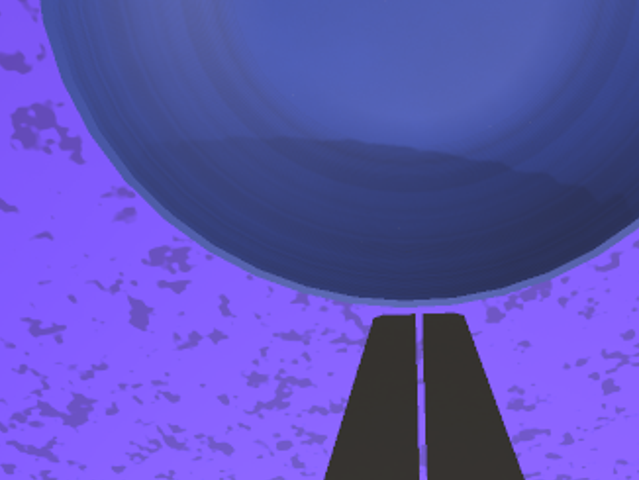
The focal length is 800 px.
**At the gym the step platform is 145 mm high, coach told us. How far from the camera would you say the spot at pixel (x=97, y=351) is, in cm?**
32.8

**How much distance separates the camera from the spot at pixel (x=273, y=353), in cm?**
32.2

